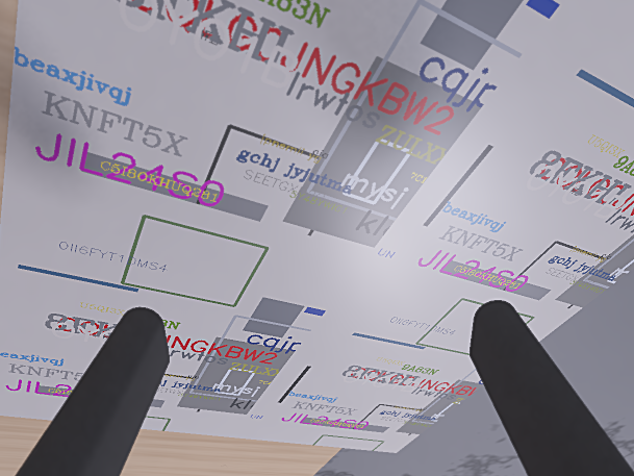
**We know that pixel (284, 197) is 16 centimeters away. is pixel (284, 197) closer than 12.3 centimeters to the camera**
no

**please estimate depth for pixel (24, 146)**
The camera is 13.7 centimeters from pixel (24, 146).

